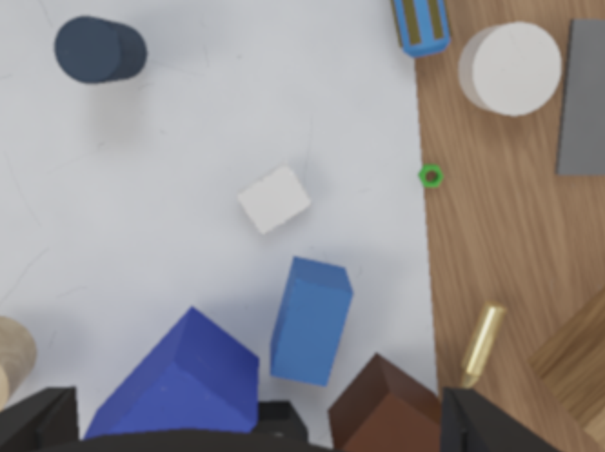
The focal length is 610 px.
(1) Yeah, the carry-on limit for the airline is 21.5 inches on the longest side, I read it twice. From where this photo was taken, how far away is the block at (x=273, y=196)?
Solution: 10.4 inches
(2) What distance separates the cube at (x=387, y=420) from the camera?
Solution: 10.5 inches
